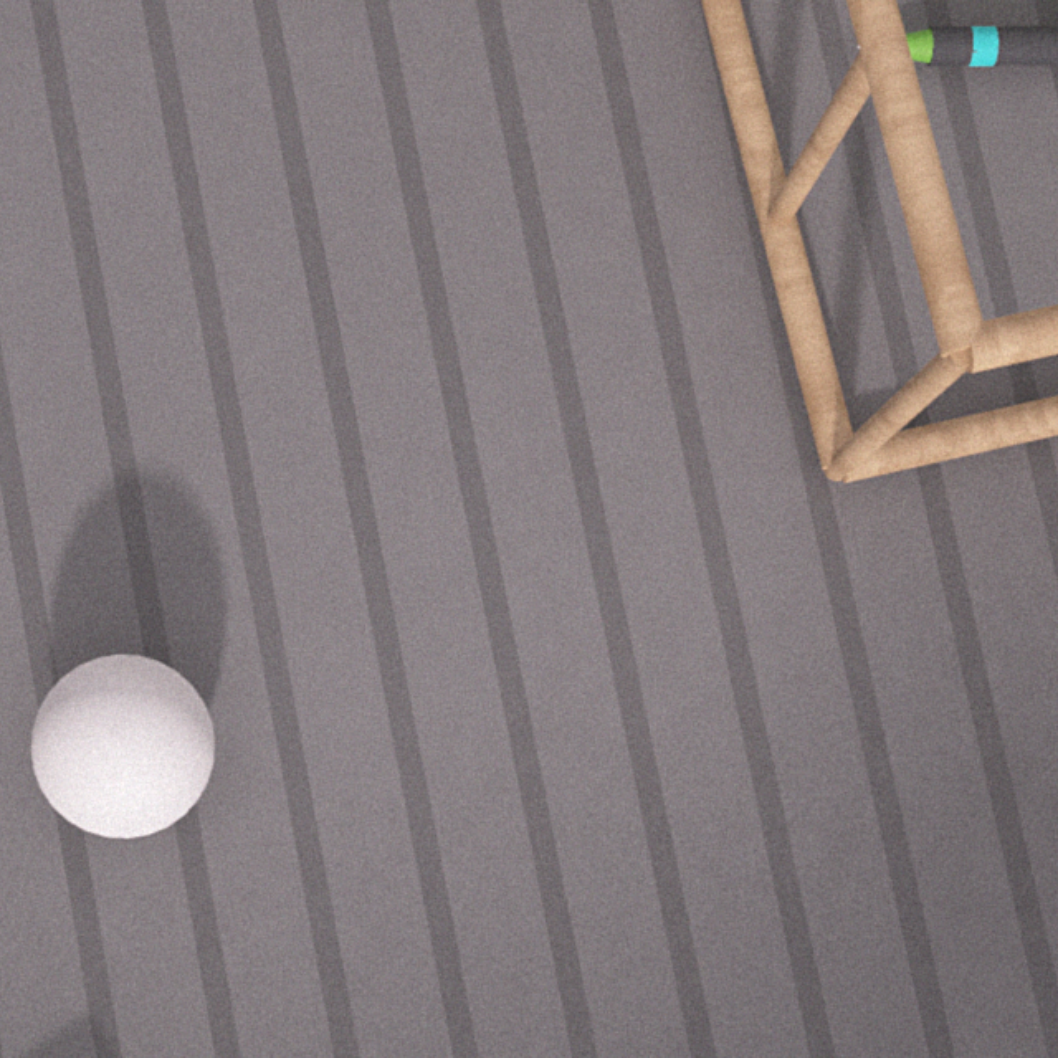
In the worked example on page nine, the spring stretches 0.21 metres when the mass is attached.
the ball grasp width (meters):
0.034
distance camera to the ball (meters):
0.453
